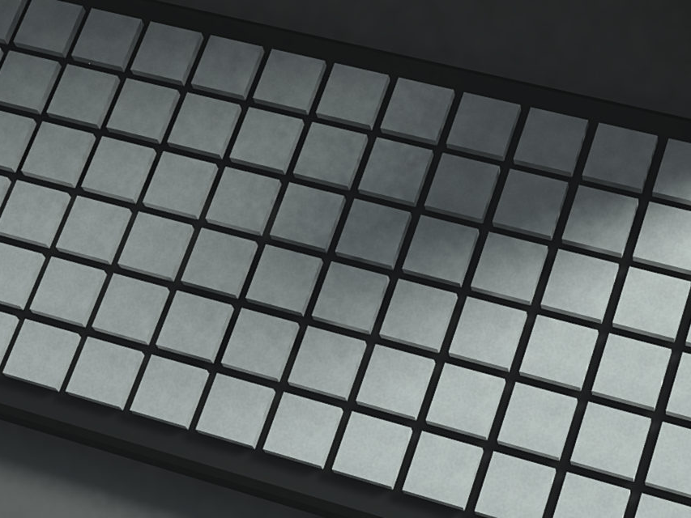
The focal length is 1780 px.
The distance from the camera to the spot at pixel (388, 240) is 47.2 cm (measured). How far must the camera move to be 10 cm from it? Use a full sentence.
It works out to 37.2 cm.
